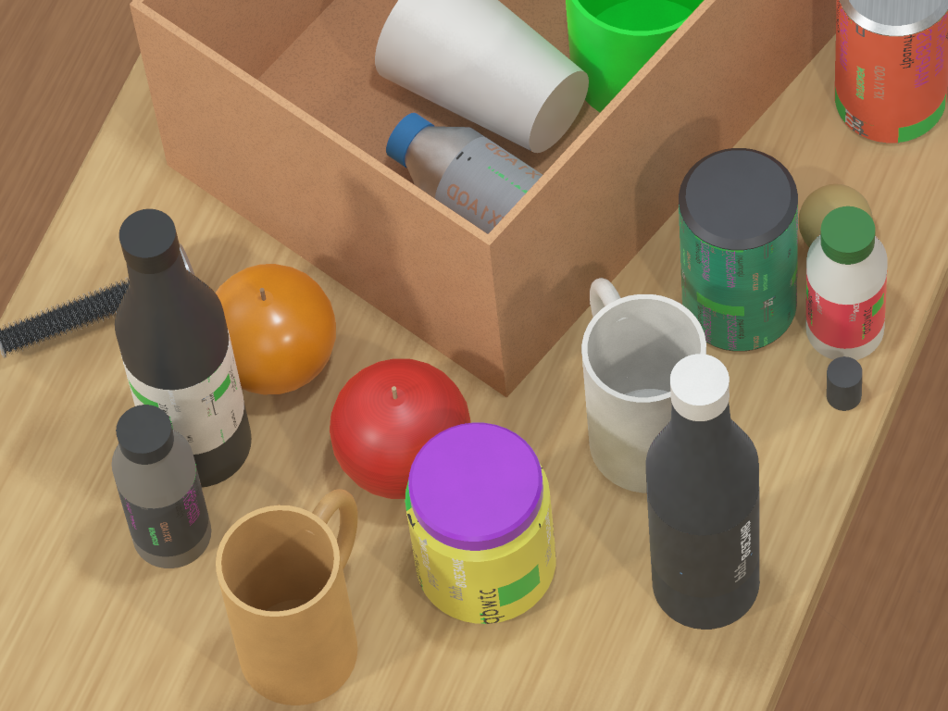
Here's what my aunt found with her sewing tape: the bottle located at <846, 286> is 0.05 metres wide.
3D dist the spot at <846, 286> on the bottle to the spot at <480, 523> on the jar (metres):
0.29
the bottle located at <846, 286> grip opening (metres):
0.05
